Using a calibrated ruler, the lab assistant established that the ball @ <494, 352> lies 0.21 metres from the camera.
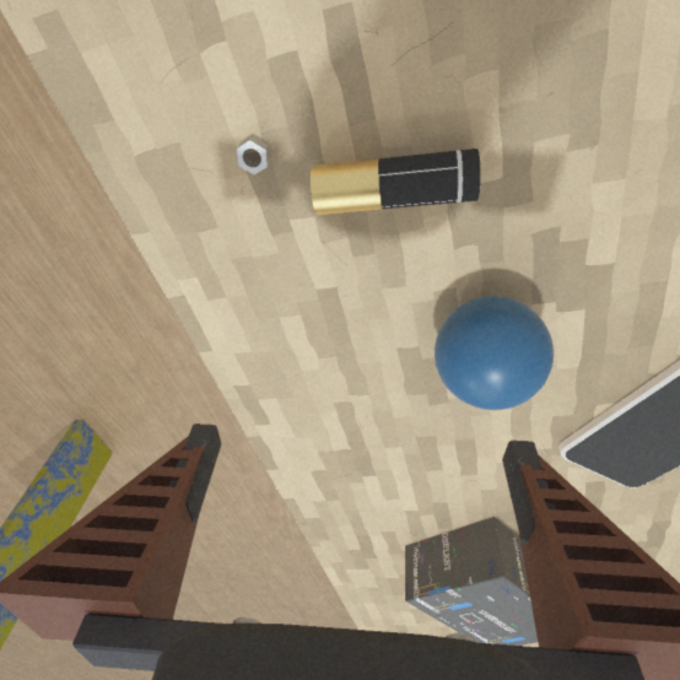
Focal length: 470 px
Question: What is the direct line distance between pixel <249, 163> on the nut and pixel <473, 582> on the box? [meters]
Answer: 0.34

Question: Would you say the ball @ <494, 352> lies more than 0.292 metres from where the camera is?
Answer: No

